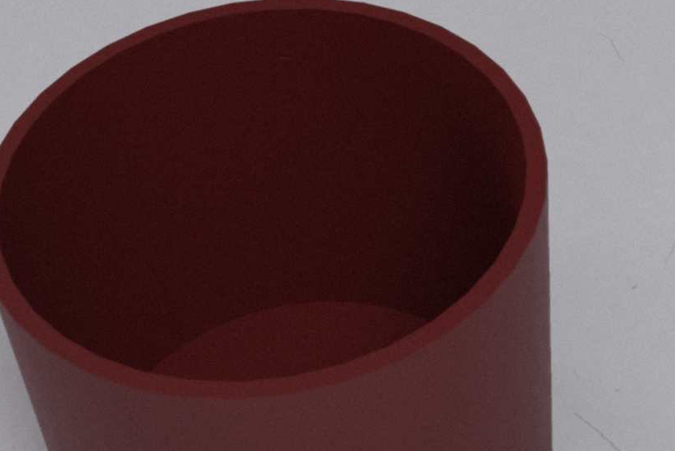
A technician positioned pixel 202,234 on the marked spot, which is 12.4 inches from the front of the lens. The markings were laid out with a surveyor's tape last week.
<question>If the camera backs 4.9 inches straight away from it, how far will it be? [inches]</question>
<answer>17.3 inches</answer>
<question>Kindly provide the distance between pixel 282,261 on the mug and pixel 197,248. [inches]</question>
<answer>0.7 inches</answer>
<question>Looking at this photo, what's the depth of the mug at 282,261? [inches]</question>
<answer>12.8 inches</answer>
